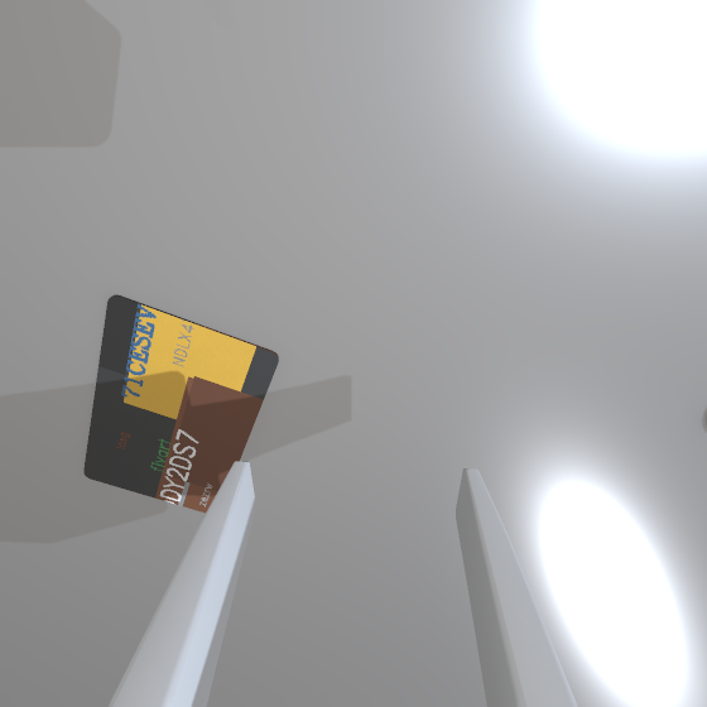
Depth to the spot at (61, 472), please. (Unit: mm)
approximately 188 millimetres
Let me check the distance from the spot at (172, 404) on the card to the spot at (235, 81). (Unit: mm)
approximately 103 millimetres
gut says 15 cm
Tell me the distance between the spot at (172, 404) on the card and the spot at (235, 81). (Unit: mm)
approximately 103 millimetres
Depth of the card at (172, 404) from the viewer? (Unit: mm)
approximately 166 millimetres
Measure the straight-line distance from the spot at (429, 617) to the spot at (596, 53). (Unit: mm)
approximately 230 millimetres
